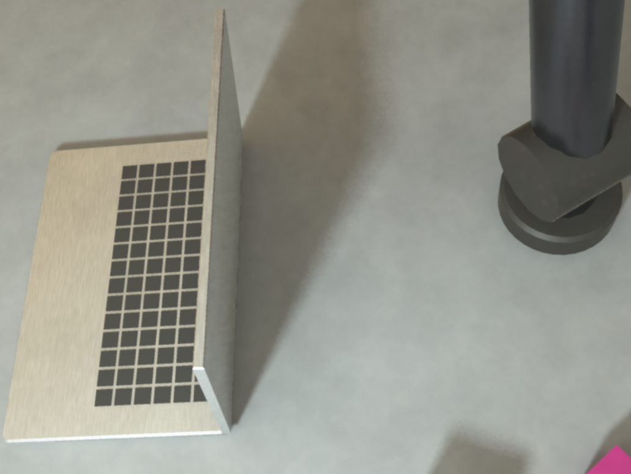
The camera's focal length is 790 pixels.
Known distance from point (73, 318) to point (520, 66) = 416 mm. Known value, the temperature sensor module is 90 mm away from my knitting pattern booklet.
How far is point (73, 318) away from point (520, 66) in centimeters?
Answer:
41.6
